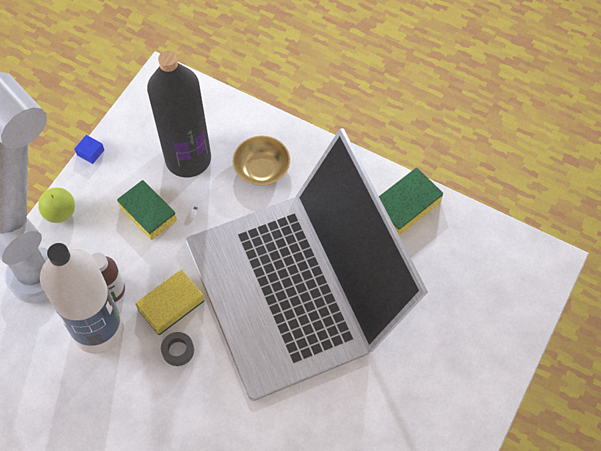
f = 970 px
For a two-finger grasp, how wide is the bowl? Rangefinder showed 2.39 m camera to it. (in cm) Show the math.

Distance ≈ 239.0 cm (from the question)
Endpoints: (232, 160), (289, 160)
Apparent size = 289 - 232 = 57 px
Actual size = distance * apparent size / focal length = 239.0 * 57 / 970 = 14.0 cm
